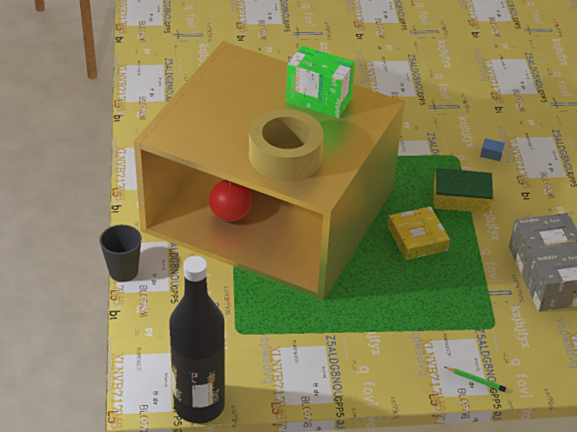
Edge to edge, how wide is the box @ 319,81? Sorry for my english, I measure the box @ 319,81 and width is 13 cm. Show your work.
Real size = 13.0 cm (from the question)
Answer: 13.0 cm
